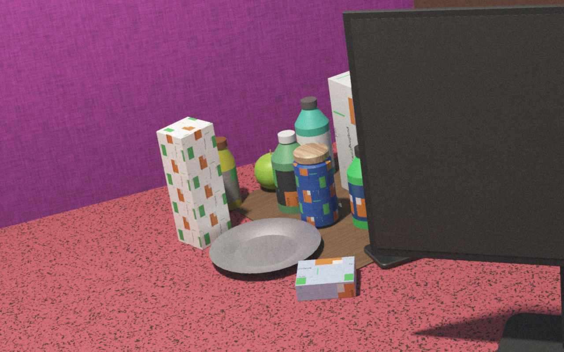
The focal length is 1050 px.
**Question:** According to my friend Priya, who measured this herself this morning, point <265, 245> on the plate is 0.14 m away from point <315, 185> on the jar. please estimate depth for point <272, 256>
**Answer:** about 1.82 m

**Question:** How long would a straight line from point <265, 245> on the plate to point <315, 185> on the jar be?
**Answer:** 0.14 m

